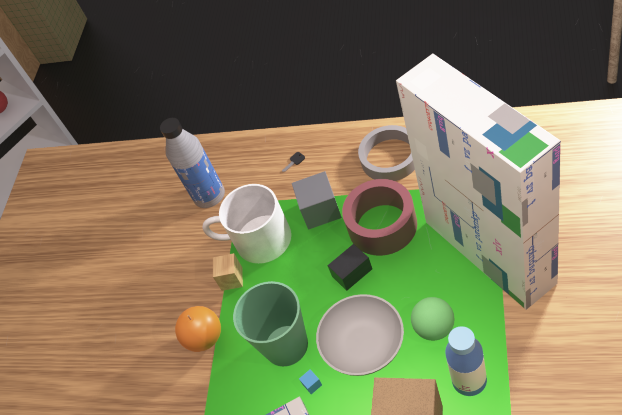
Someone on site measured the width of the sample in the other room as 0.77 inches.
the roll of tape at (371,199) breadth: 3.9 inches.
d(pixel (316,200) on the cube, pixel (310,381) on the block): 10.7 inches.
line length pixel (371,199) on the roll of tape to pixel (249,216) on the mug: 7.6 inches.
